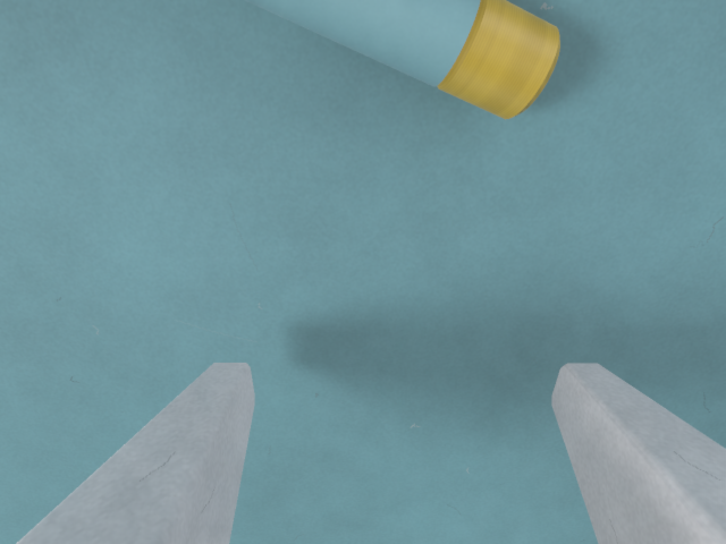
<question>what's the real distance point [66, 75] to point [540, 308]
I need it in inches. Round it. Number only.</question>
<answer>4</answer>
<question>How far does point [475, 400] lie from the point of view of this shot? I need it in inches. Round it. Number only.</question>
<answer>5</answer>
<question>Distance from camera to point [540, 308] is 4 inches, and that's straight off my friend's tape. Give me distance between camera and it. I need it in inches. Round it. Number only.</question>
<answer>4</answer>
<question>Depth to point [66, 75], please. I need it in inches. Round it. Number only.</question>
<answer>3</answer>
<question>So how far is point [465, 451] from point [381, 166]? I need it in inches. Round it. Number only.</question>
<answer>3</answer>
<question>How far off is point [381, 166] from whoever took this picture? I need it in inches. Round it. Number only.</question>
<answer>3</answer>
